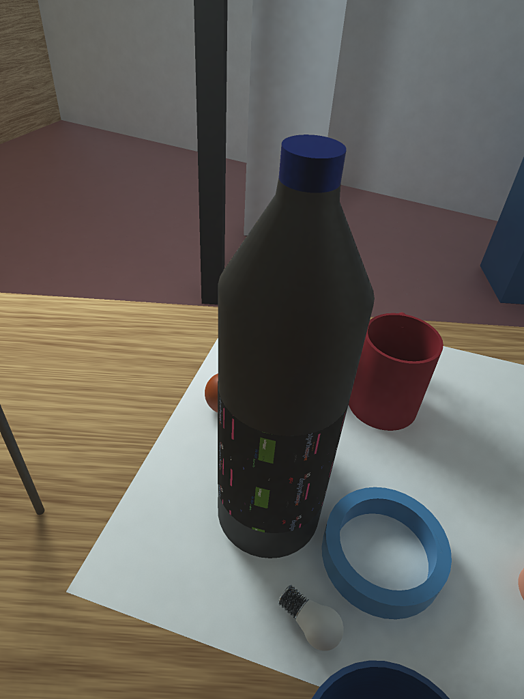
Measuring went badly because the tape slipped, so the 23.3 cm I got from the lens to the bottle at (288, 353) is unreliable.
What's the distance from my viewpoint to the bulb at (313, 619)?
34.9 cm, roughly.
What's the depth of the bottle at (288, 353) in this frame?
Roughly 25.9 cm.
